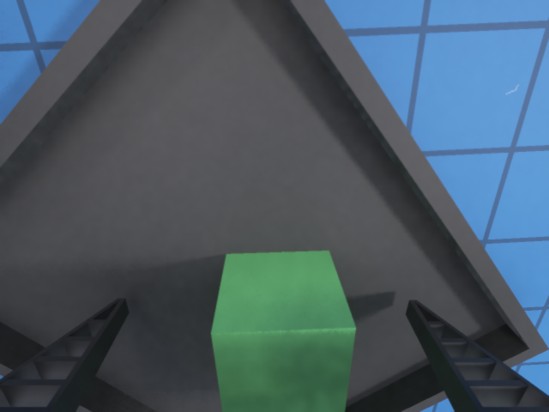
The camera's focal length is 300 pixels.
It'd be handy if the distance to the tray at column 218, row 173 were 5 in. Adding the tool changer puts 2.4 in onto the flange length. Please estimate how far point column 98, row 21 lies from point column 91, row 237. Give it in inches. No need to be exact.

3

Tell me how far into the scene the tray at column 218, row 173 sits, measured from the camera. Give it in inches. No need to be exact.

4

